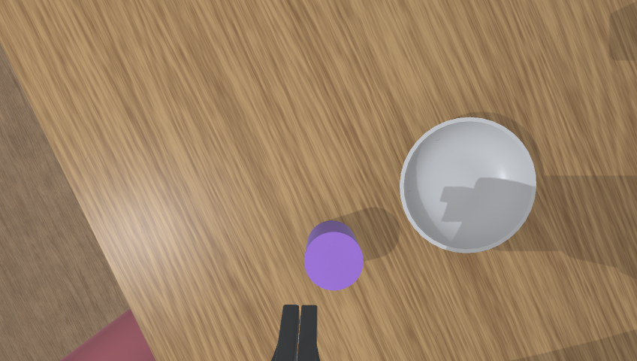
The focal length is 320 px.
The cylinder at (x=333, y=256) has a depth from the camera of 21.9 cm.
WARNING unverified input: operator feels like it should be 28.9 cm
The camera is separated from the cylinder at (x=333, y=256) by 21.9 cm.
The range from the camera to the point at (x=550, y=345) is 26.6 cm.
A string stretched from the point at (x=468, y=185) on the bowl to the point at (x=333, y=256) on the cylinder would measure 12.5 cm.
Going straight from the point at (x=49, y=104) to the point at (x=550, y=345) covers 45.5 cm.
